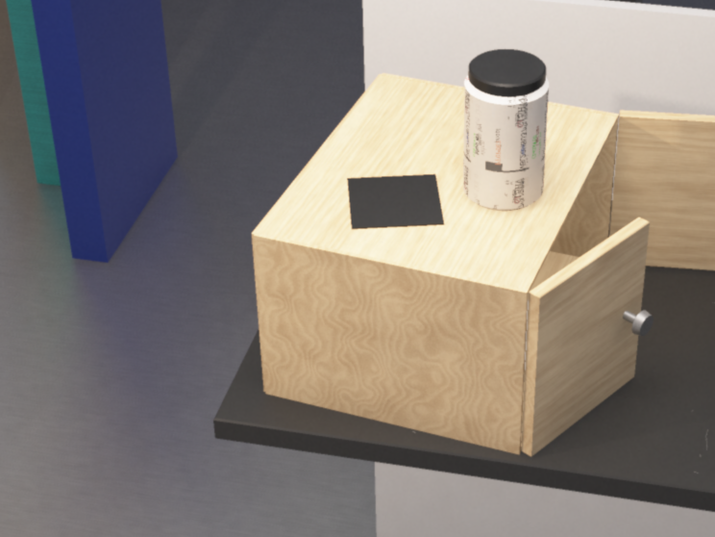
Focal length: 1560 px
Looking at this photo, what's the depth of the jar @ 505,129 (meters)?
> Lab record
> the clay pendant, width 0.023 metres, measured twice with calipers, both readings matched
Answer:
1.6 metres
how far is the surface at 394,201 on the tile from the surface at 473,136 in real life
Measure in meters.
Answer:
0.1 metres
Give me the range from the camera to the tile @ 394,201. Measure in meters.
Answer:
1.6 metres
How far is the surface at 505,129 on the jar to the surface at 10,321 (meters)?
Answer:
2.1 metres
